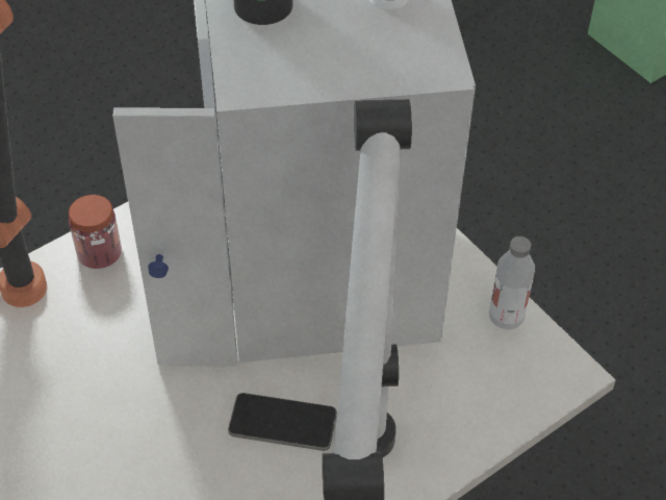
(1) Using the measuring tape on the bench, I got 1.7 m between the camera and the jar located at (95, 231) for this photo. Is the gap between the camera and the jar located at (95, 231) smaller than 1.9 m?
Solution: yes
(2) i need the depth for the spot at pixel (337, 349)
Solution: 1.7 m
